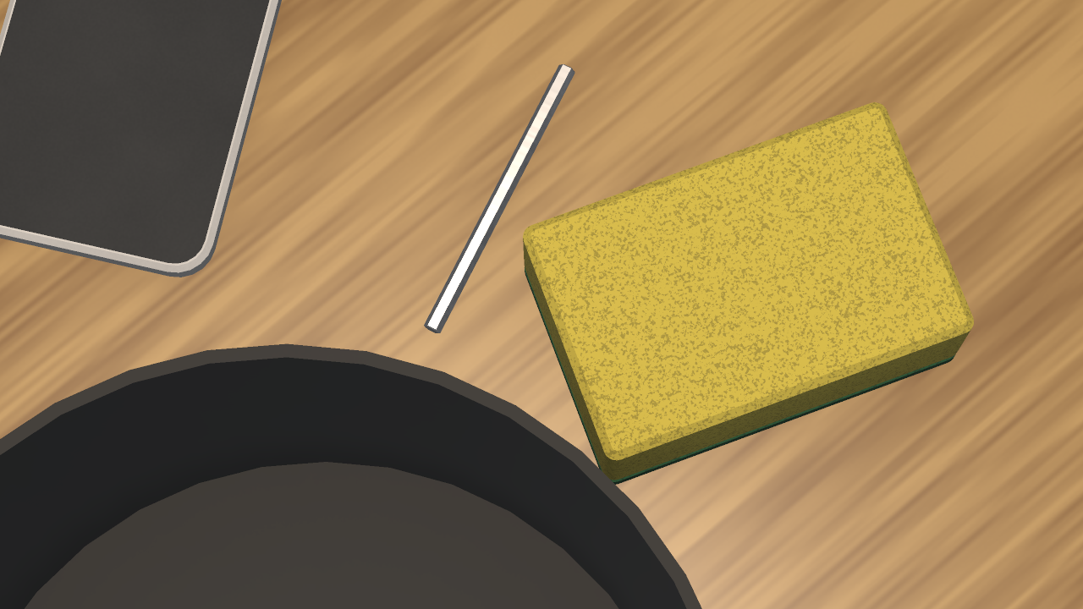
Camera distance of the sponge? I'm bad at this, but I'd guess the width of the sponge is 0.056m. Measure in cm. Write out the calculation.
Actual size ~ 6.9 cm
Opposite edges: (700, 164), (794, 418)
Apparent size = sqrt((794 - 700)**2 + (418 - 164)**2) = 271 px
Focal length ~ 2910 px
Depth = focal length * actual size / apparent size = 2910 * 6.9 / 271 = 74.1 cm
